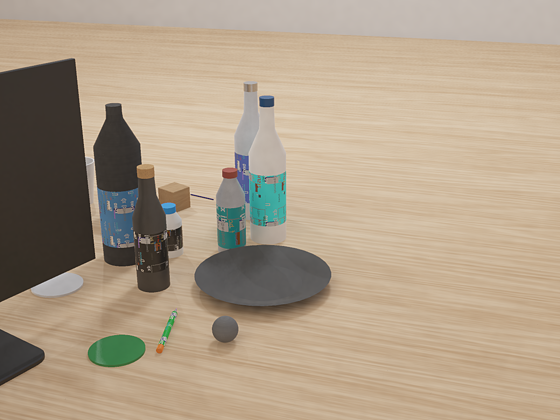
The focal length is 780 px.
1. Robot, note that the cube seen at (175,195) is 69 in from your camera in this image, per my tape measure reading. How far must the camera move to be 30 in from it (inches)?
39 in
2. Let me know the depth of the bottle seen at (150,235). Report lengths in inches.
53.8 in
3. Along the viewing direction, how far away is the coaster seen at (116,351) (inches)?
48 in
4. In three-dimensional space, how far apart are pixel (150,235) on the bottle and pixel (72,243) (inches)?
5.4 in
